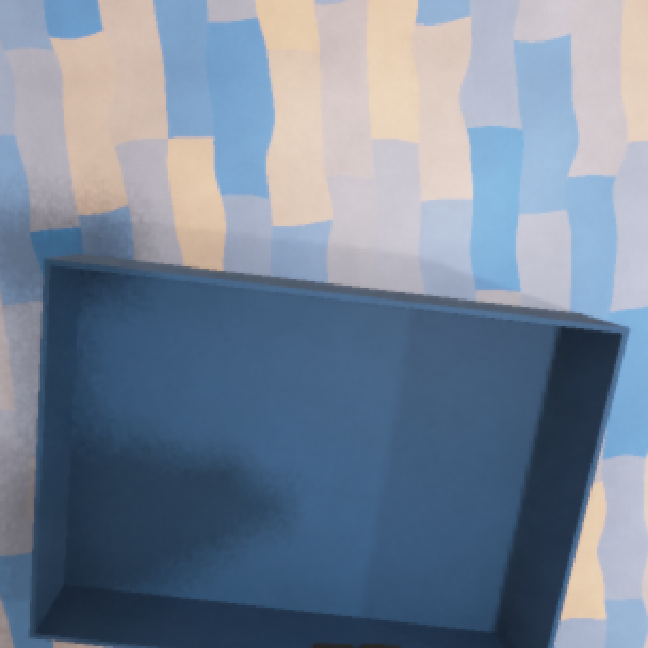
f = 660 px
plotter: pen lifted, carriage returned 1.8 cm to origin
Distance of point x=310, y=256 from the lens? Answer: Around 30.4 cm.
